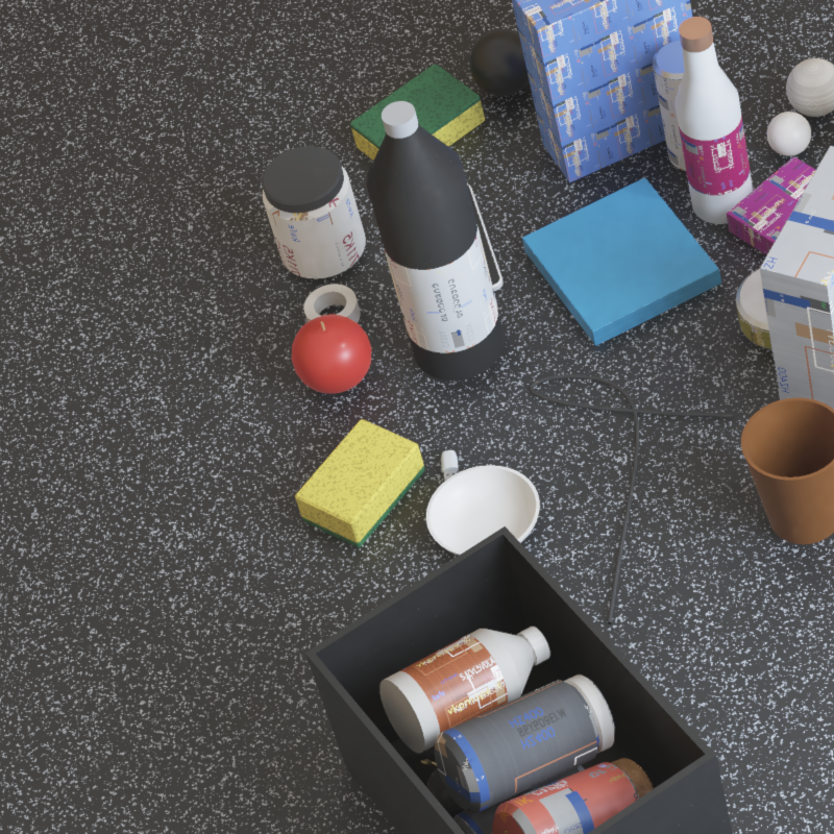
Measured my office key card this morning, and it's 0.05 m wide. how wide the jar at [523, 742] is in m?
0.07 m.

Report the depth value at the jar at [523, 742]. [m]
2.62 m.

